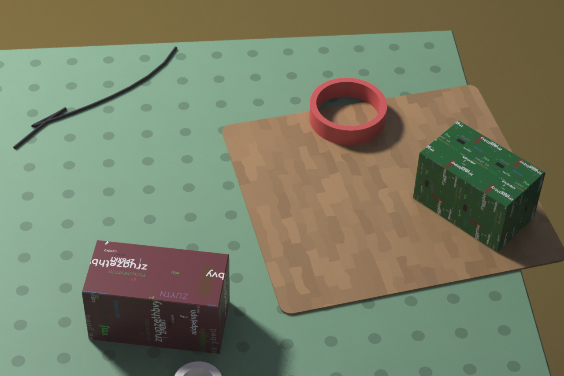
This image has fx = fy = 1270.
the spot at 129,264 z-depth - 4 feet
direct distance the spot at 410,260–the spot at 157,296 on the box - 1 foot
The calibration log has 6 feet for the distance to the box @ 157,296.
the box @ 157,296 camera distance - 6 feet
